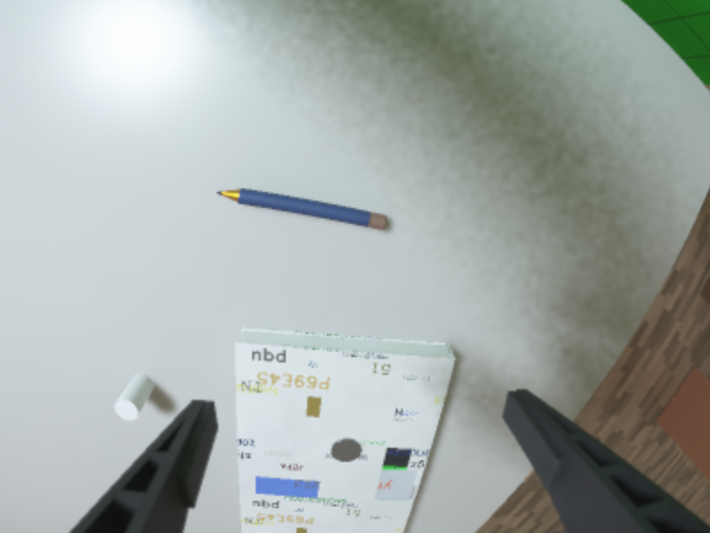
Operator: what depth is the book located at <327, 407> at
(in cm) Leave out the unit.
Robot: 30.9
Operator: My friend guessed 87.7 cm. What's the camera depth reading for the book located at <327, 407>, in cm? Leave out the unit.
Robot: 30.9
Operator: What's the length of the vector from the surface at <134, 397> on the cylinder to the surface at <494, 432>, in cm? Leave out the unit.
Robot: 31.3
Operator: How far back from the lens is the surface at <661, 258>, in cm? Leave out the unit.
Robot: 32
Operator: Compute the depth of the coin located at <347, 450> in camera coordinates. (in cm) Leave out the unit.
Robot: 32
